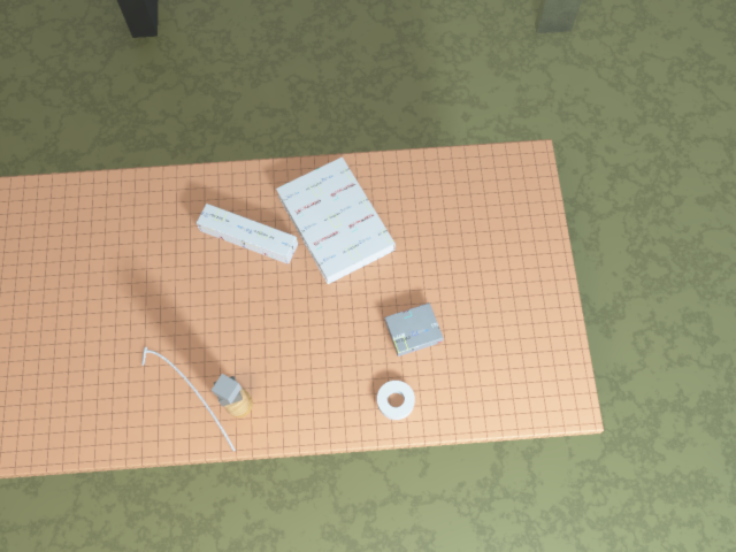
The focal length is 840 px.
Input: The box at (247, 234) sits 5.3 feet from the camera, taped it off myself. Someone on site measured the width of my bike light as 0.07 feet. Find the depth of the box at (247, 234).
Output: Based on your figure, 5.3 feet.
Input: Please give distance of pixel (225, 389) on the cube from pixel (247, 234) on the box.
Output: Straight line: 1.2 feet.
